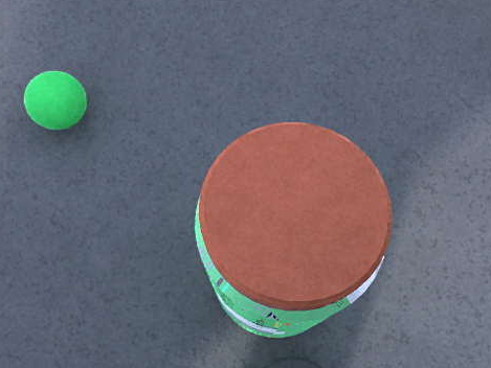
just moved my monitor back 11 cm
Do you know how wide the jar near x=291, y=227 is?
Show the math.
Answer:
Depth ≈ 18.6 cm
Edge pixels: (205, 266), (381, 178)
Size in the image = √((381 - 205)² + (266 - 178)²) = 197 px
Focal length ≈ 490 px
True size = depth × size in the image / focal length = 18.6 × 197 / 490 = 7.5 cm
